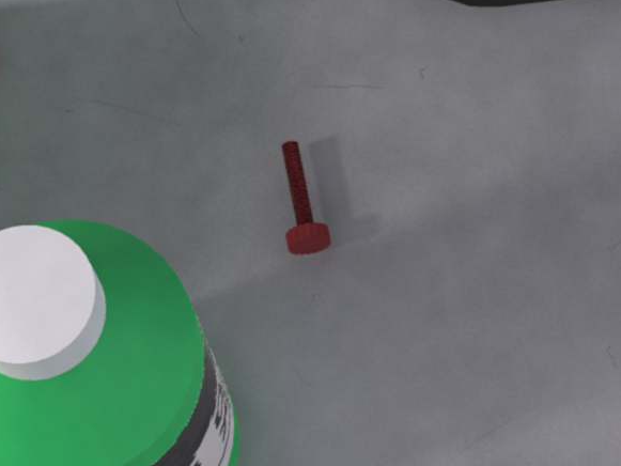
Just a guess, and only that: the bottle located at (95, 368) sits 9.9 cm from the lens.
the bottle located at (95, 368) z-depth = 41.8 cm.
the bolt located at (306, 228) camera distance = 53.4 cm.
